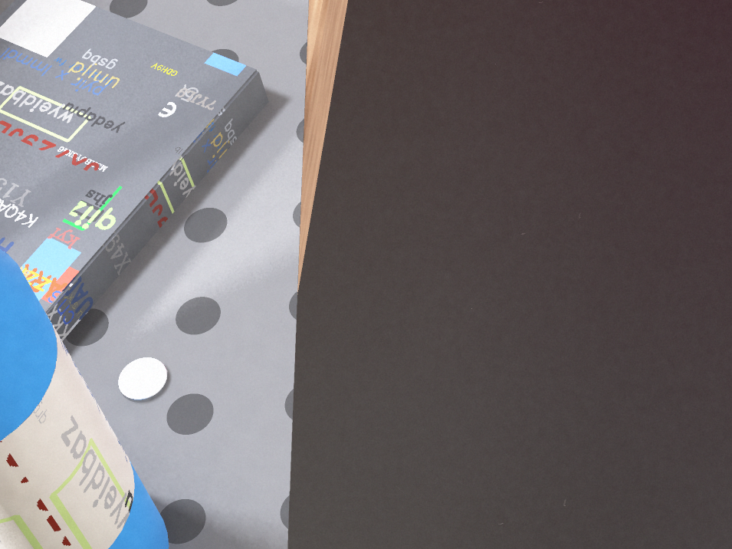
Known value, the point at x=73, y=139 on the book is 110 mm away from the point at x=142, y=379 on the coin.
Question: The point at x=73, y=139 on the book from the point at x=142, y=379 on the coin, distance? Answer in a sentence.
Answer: Between the point at x=73, y=139 on the book and the point at x=142, y=379 on the coin, the distance is 110 mm.

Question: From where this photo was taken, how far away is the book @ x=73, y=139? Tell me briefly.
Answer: The book @ x=73, y=139 is at a depth of 660 mm.

